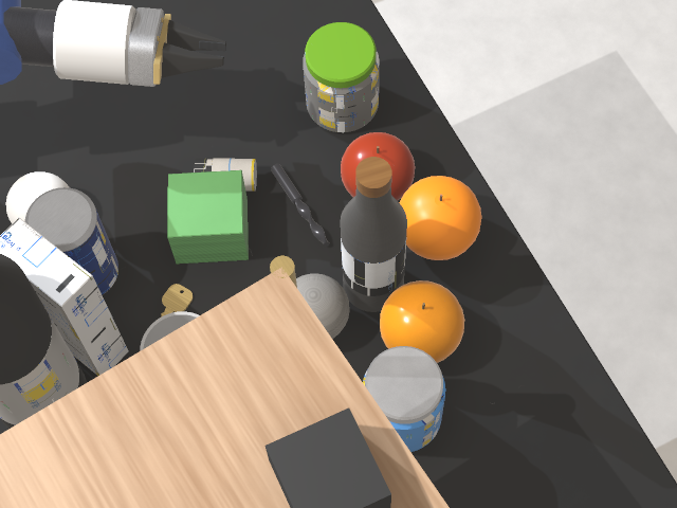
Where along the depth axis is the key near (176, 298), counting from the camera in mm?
Around 1288 mm.
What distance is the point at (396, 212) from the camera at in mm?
Around 1140 mm.
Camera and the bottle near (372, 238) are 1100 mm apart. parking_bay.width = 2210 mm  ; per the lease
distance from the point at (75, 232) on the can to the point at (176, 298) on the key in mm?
Around 137 mm.
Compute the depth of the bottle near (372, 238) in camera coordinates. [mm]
1100 mm.
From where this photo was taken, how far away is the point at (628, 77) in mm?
Around 2311 mm.
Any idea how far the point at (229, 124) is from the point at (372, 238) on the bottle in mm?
Around 288 mm.
